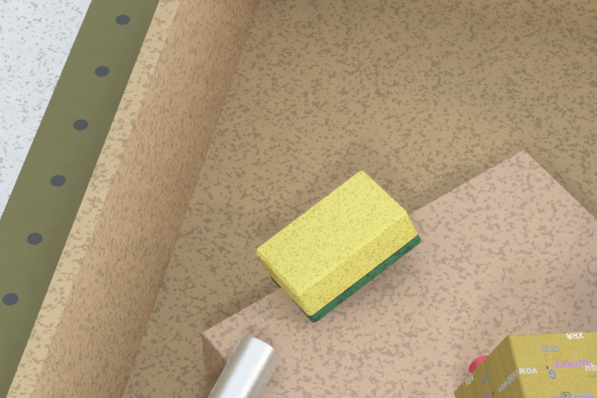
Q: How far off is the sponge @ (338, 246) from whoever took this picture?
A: 141 cm
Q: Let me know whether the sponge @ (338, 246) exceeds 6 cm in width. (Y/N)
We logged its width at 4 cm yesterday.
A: N
